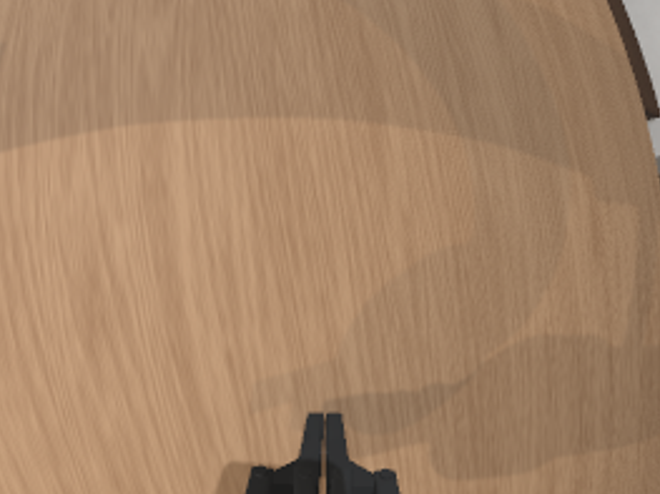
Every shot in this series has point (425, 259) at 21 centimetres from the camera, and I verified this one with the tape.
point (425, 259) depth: 21 centimetres
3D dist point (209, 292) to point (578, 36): 37.8 centimetres
